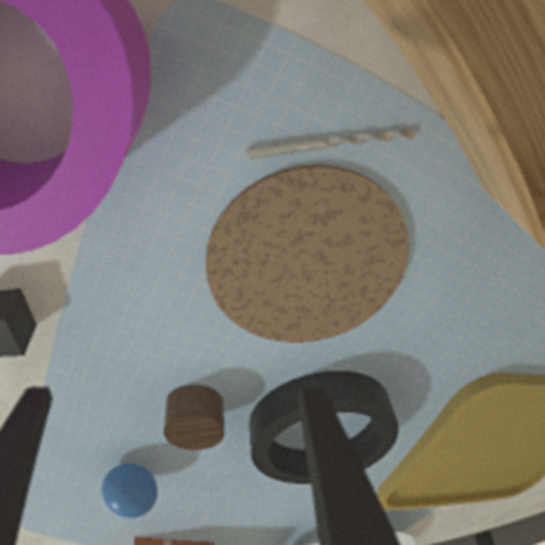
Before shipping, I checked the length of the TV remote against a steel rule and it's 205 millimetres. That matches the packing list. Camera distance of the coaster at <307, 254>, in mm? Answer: roughly 216 millimetres
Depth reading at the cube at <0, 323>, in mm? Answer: roughly 192 millimetres
